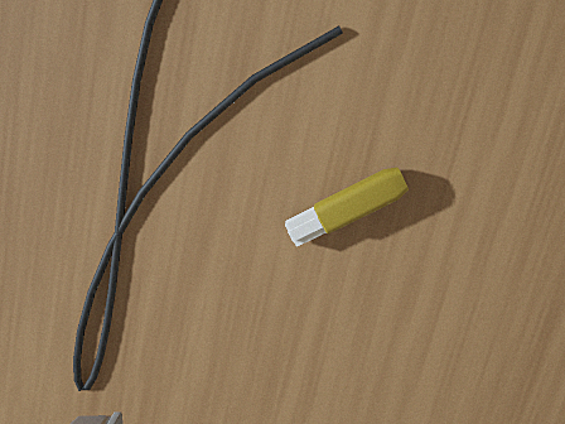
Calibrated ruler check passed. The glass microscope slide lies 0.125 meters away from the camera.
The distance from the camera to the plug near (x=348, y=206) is 0.267 meters.
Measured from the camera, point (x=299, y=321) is 0.295 meters away.
